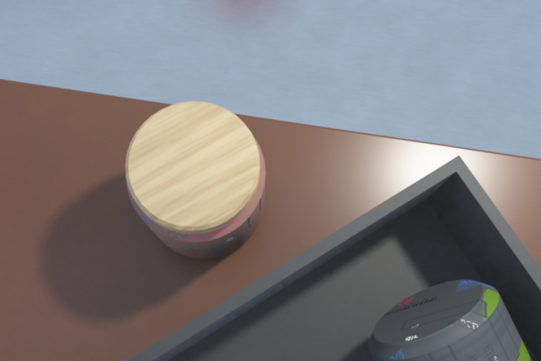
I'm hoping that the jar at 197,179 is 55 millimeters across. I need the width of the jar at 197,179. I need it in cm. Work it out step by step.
Depth ≈ 36.9 cm
Endpoints: (126, 180), (265, 180)
Span in pixels = 265 − 126 = 139 px
Focal length ≈ 660 px
Actual span = depth × span in pixels / focal length = 36.9 × 139 / 660 = 7.8 cm
